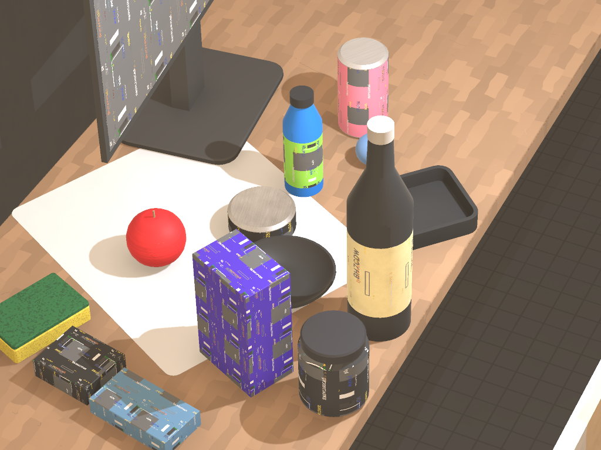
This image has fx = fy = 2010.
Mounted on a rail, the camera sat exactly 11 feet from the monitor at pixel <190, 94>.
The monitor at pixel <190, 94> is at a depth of 11 feet.
